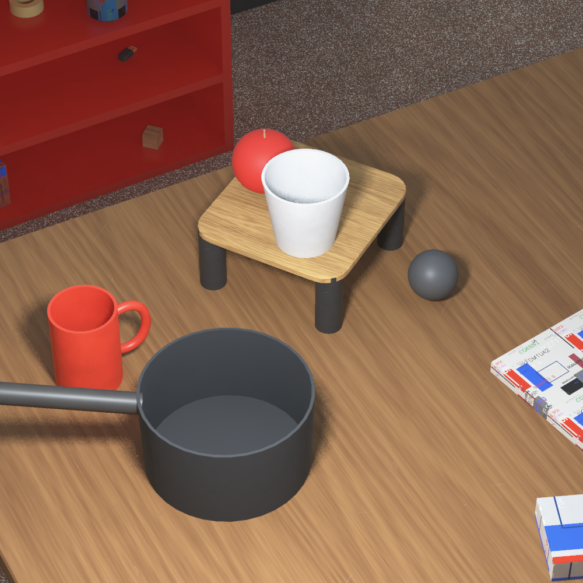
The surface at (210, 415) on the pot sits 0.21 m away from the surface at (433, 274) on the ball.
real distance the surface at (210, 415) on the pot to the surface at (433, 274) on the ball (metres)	0.21
